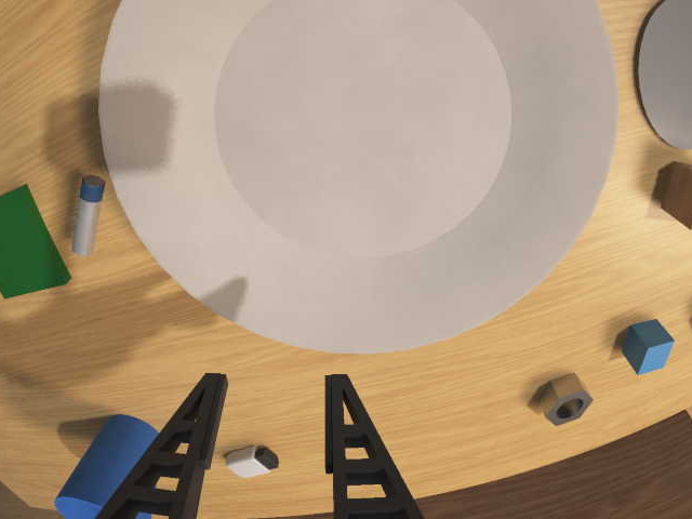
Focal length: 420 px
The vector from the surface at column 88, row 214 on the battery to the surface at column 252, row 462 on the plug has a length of 23.9 cm.
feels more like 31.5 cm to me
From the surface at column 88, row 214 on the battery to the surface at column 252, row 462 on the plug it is 23.9 cm.
